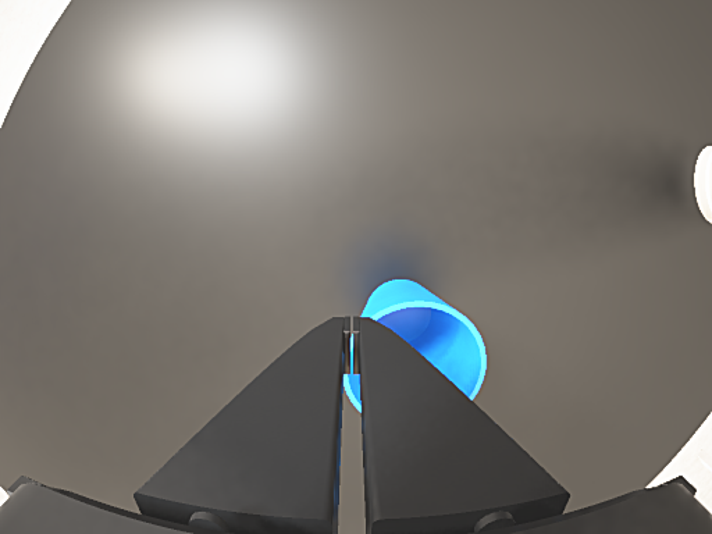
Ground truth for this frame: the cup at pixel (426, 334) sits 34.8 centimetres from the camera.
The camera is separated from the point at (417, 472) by 5.8 centimetres.
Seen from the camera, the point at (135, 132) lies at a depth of 33.3 centimetres.
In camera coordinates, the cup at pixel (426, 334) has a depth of 34.8 centimetres.
